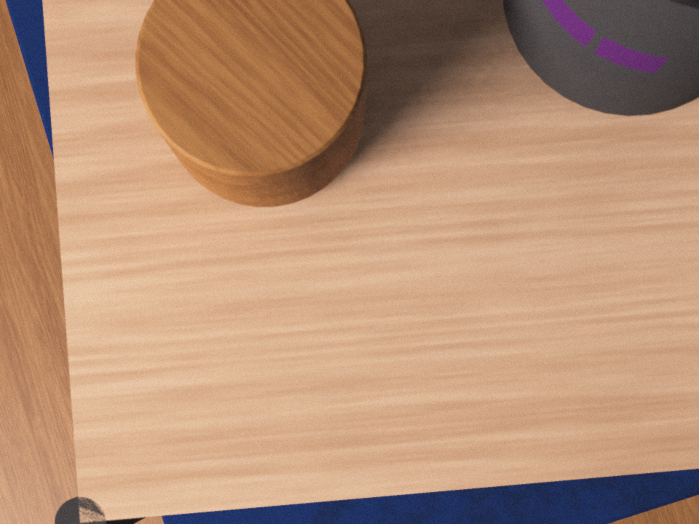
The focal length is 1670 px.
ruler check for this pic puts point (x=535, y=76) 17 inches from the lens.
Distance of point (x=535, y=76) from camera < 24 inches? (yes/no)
Yes

